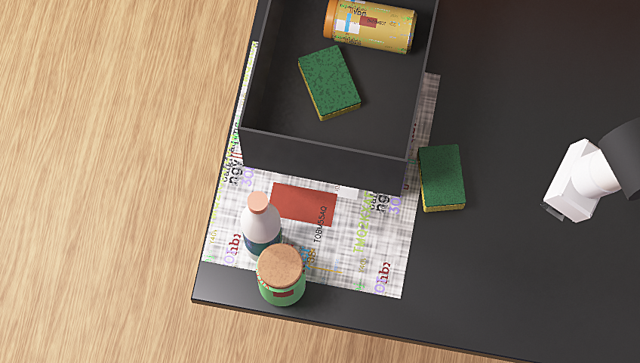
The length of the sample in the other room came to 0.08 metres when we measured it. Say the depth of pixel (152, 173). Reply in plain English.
Its depth is about 2.96 metres.

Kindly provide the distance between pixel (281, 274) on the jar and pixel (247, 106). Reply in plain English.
Somewhere around 0.26 metres.

